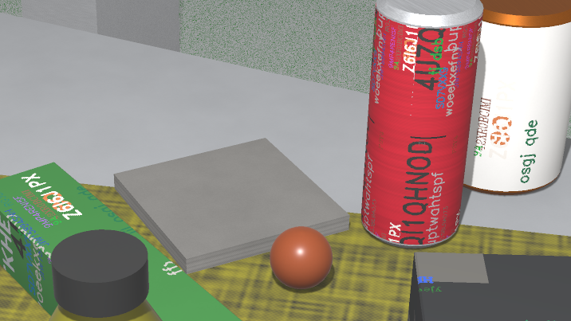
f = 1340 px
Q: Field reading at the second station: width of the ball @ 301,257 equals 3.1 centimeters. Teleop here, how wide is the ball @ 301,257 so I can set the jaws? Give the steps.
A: Actual size = 3.1 cm (as stated)
So the width is 3.1 cm.
